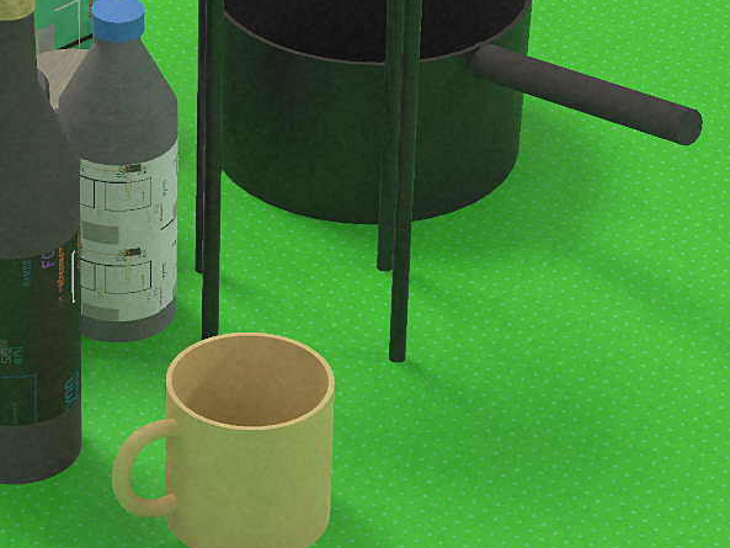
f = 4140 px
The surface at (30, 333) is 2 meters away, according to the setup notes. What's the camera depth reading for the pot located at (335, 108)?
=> 2.21 meters
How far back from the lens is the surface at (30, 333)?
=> 2 meters
